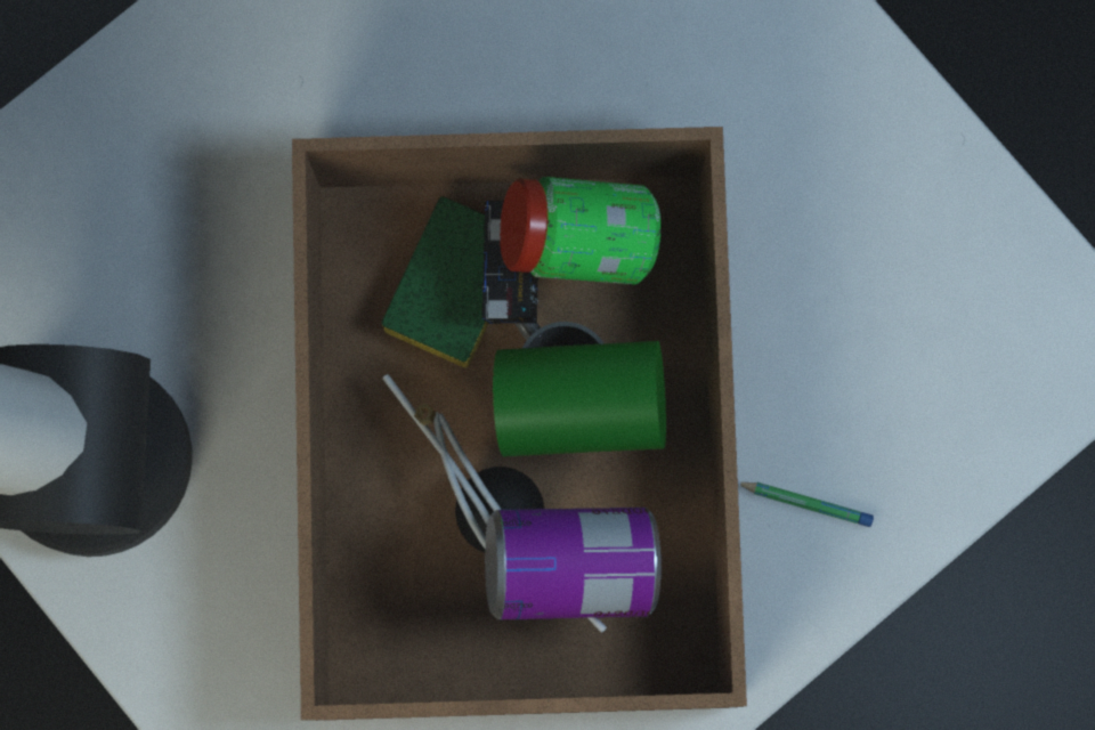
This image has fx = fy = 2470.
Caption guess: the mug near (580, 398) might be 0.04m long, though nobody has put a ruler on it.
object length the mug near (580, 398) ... 0.11m
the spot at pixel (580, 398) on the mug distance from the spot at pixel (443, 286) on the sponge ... 0.18m
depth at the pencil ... 1.79m
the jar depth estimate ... 1.67m
